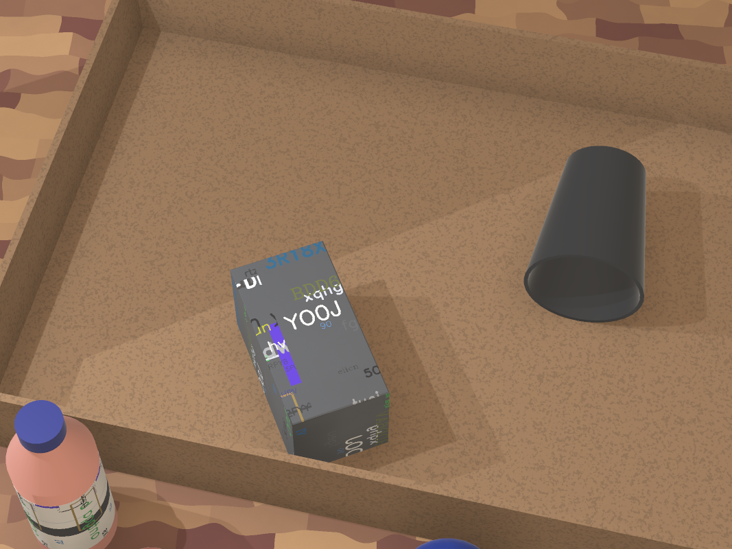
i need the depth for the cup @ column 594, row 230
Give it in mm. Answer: 1135
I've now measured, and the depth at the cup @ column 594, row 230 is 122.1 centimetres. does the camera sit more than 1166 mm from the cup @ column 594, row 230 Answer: yes
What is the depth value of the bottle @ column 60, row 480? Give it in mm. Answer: 1076
